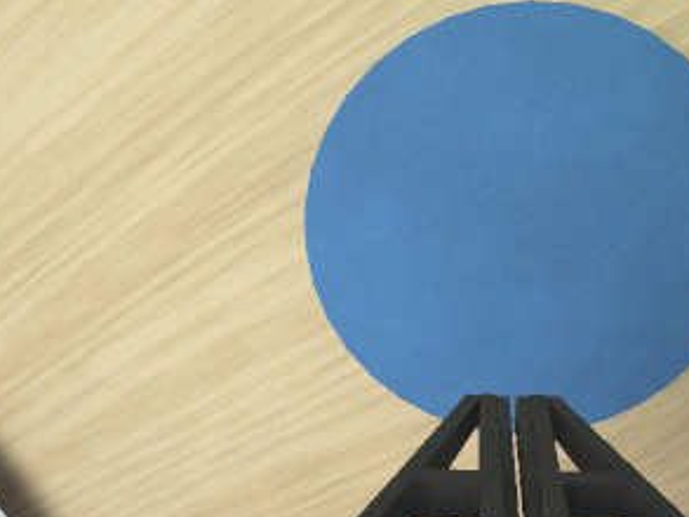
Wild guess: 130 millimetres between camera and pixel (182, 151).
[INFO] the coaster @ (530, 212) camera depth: 158 millimetres.
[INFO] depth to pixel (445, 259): 164 millimetres.
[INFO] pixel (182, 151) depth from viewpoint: 169 millimetres.
